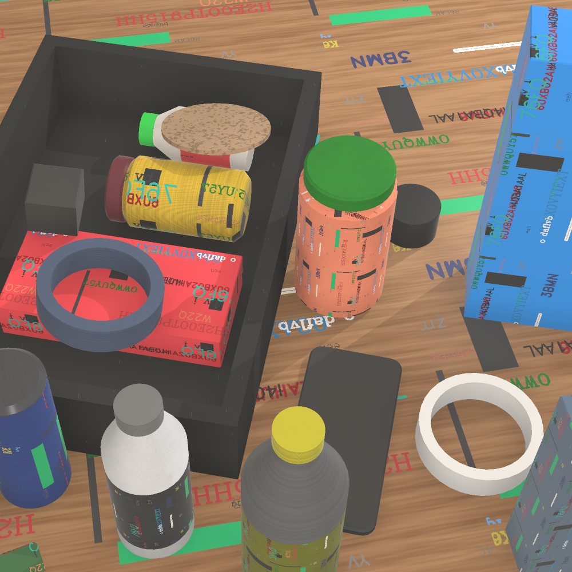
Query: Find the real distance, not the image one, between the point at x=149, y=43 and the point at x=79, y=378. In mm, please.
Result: 417 millimetres.
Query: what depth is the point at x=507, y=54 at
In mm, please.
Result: 1118 millimetres.
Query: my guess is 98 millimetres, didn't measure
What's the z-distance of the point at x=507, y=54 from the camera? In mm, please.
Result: 1118 millimetres.
